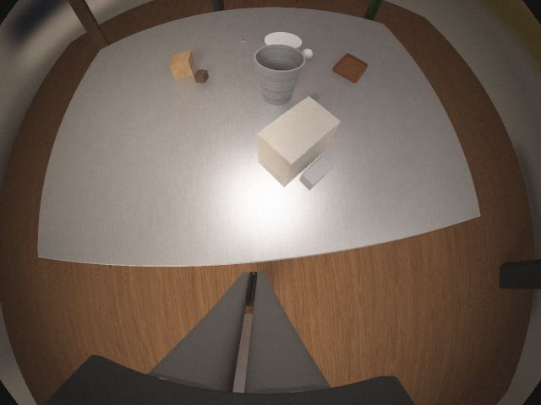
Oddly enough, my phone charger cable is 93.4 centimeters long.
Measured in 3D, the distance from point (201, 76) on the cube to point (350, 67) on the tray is 33.9 centimeters.
